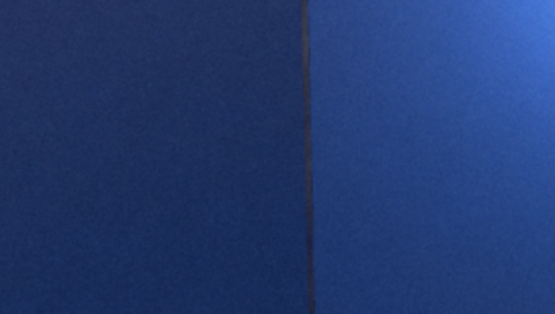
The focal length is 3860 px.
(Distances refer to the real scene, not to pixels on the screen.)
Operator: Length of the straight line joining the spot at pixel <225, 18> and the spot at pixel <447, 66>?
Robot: 16 cm
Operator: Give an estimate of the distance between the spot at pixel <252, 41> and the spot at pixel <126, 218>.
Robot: 18 cm
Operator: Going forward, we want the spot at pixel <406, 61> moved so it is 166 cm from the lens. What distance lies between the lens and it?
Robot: 266 cm
